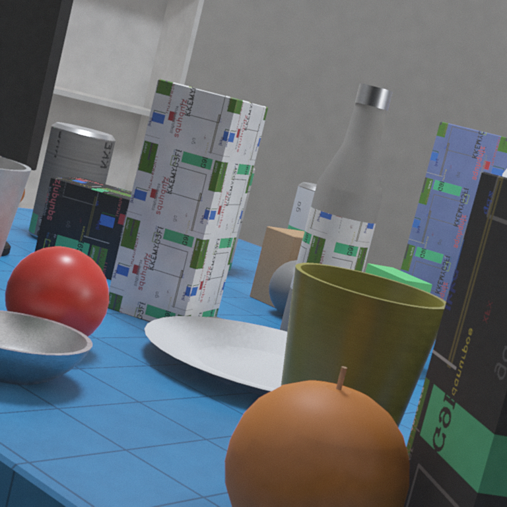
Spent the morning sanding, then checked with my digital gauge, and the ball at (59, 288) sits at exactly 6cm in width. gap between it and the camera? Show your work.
Actual size = 6.0 cm (given)
Opposite edges: (13, 271), (108, 301)
Size in the image = sqrt((108 - 13)^2 + (301 - 271)^2) = 100 px
Focal length: about 1000 px
Depth = focal length * actual size / size in the image = 1000 * 6.0 / 100 = 60.0 cm
